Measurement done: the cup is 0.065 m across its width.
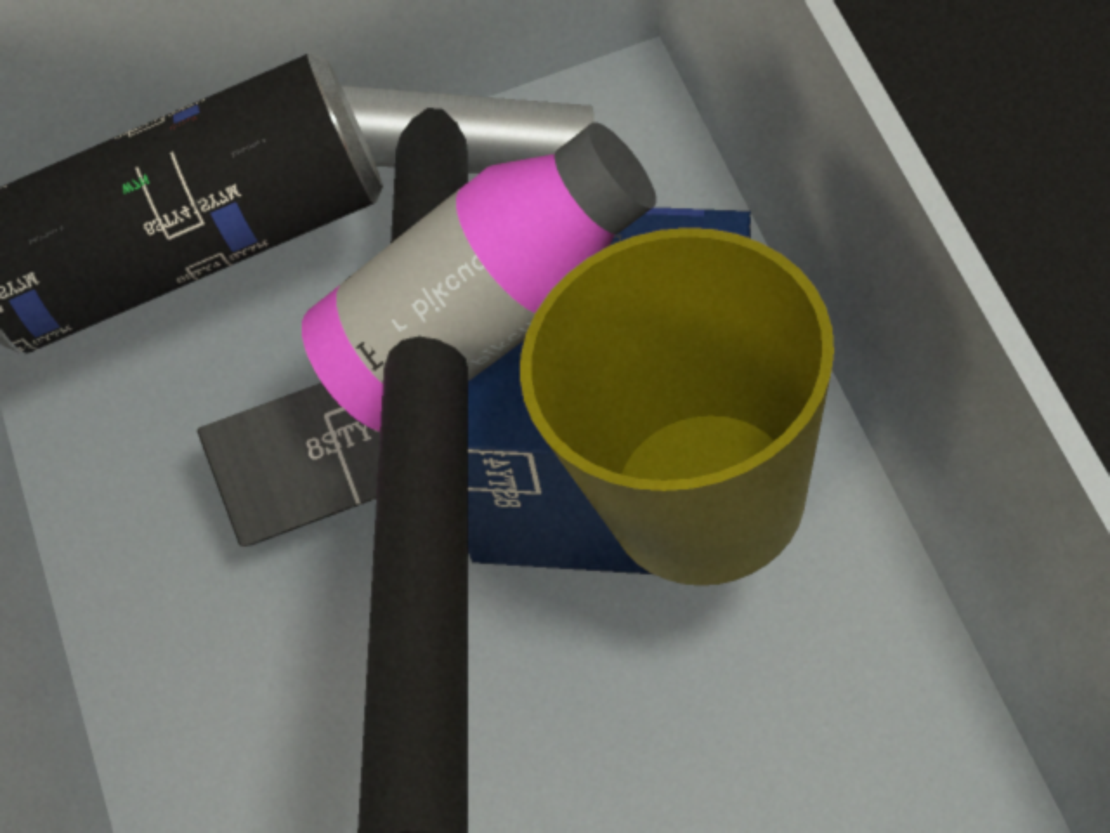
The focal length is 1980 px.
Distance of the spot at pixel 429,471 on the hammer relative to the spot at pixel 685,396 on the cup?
~0.078 m

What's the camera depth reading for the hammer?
~0.428 m

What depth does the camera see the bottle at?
~0.457 m

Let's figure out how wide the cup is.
0.065 m

